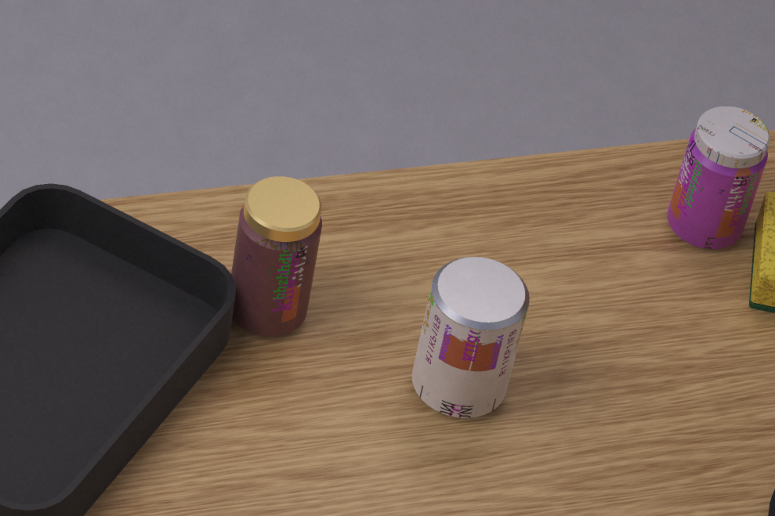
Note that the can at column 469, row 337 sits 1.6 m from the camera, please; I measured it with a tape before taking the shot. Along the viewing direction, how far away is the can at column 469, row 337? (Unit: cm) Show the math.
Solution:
Distance = 160.0 cm (from the question)
Answer: 160.0 cm
